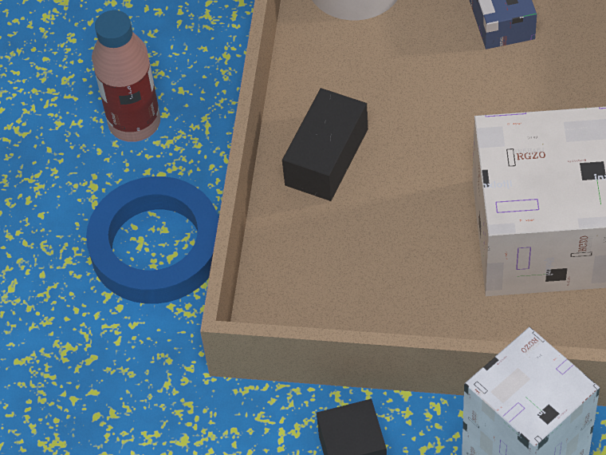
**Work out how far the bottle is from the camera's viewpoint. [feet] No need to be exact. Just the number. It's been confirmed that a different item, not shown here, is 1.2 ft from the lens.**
5

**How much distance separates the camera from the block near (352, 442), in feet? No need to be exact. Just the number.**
5

